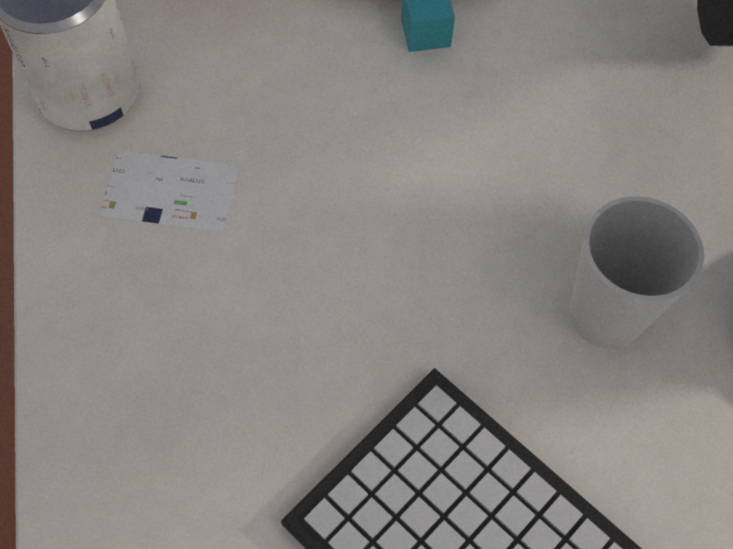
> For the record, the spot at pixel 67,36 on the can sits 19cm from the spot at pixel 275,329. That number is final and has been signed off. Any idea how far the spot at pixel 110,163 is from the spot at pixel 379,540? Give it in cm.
27.3 cm.
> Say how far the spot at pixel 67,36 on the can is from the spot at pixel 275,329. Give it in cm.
19 cm.
